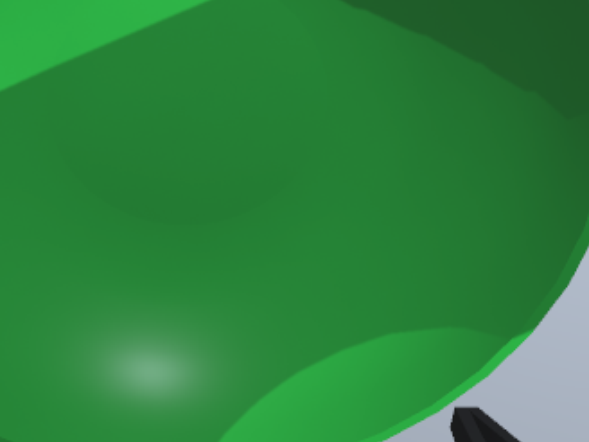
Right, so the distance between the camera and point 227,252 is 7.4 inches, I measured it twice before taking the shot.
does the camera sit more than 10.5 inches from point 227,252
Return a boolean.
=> False
